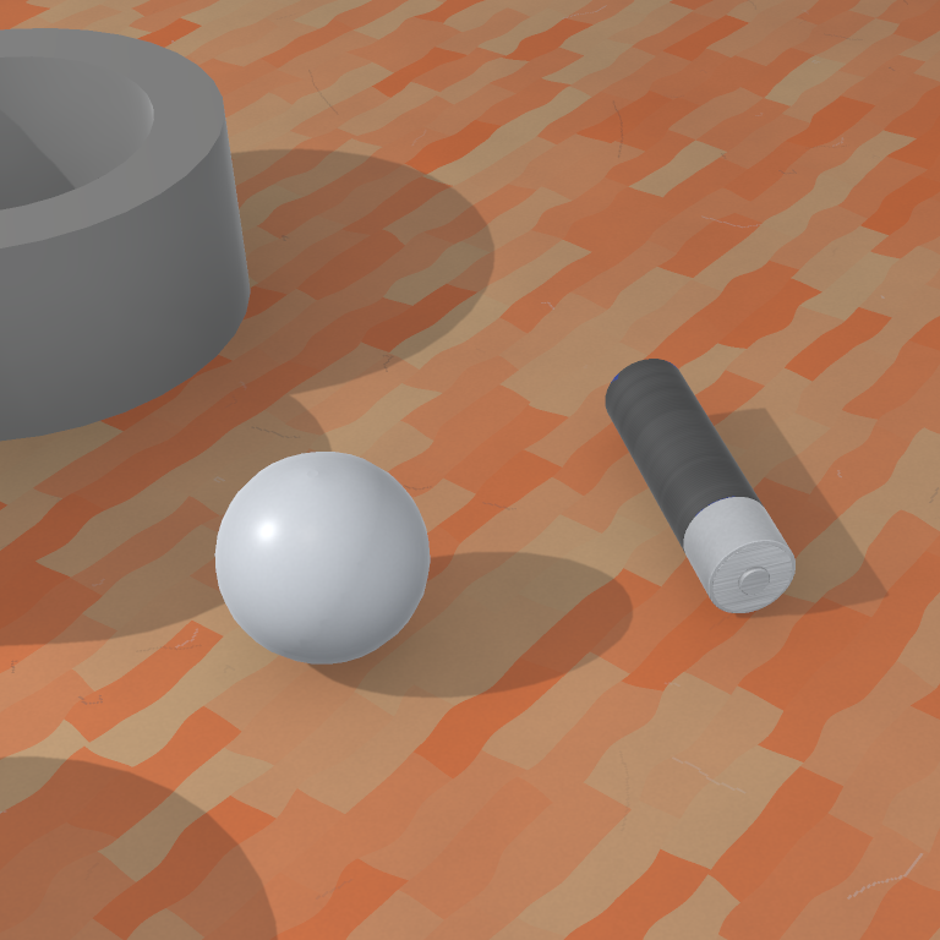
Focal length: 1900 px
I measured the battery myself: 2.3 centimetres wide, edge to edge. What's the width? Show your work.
Actual span ≈ 2.3 cm (from the question)
So the width is 2.3 cm.
